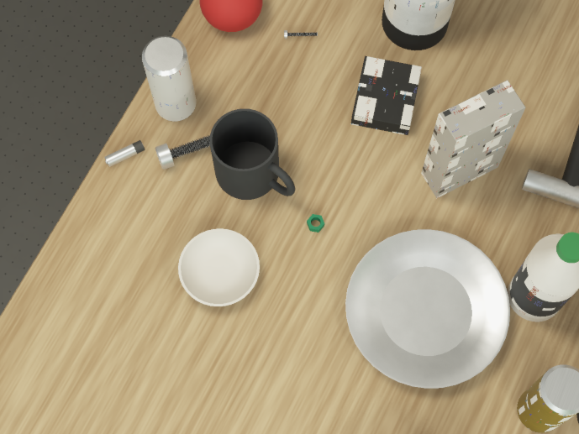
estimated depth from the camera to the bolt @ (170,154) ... 1.33 m
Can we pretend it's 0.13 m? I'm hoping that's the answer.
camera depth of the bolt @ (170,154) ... 1.33 m
